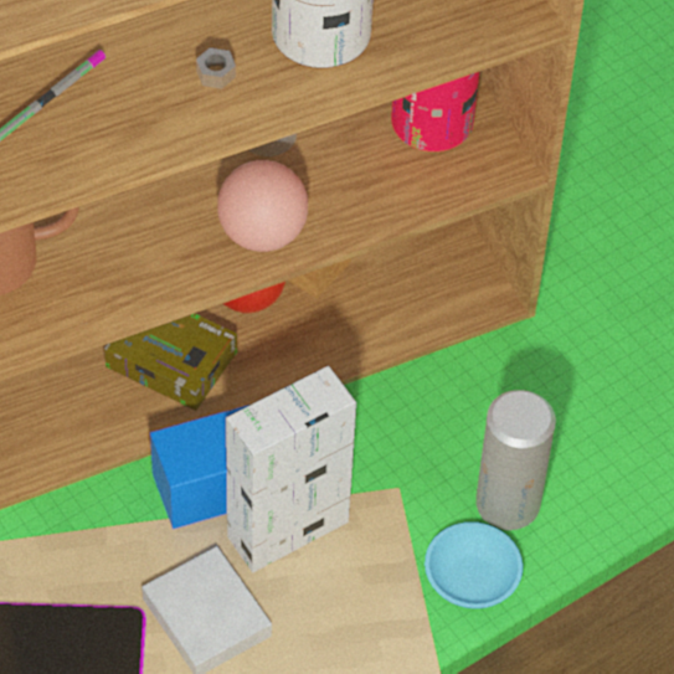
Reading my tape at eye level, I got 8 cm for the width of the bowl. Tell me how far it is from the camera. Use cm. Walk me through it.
True size ≈ 8.0 cm, as given
Edge pixels: (426, 565), (521, 565)
Size in pixels = 521 - 426 = 95 px
Focal length ≈ 2630 px
Distance from the camera = focal length * true size / size in pixels = 2630 * 8.0 / 95 = 221.5 cm
